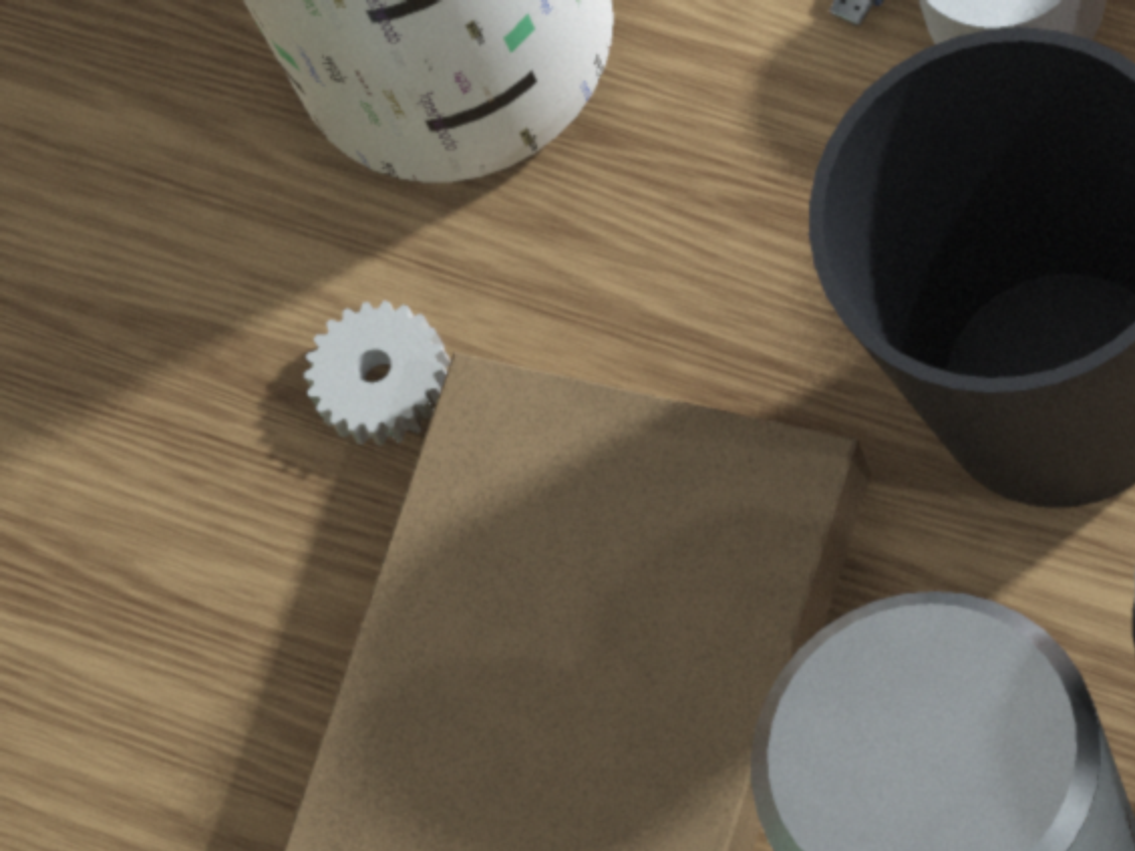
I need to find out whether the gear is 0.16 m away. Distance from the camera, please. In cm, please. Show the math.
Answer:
True size ≈ 2.9 cm
Endpoints: (317, 351), (438, 394)
Apparent size = √((438 - 317)² + (394 - 351)²) = 128 px
Focal length ≈ 5400 px
Depth = focal length × true size / apparent size = 5400 × 2.9 / 128 = 122.3 cm
